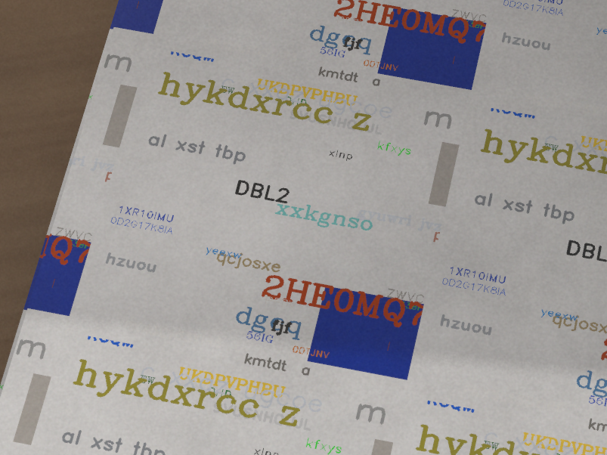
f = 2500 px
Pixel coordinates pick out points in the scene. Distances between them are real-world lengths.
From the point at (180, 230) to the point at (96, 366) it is 4 cm.
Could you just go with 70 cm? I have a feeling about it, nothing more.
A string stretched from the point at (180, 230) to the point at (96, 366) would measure 4 cm.
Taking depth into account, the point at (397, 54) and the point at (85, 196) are 8 cm apart.
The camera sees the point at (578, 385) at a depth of 51 cm.
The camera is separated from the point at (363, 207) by 53 cm.
